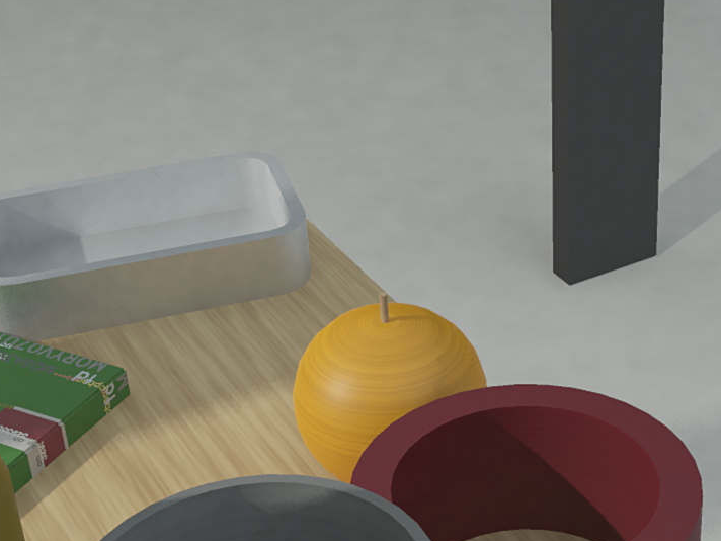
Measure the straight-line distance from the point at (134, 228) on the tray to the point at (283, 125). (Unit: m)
around 1.985m

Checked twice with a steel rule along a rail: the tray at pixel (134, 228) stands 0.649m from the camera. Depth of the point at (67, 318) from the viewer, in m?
around 0.585m

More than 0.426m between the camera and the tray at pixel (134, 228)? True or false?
true

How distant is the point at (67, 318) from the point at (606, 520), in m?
around 0.221m

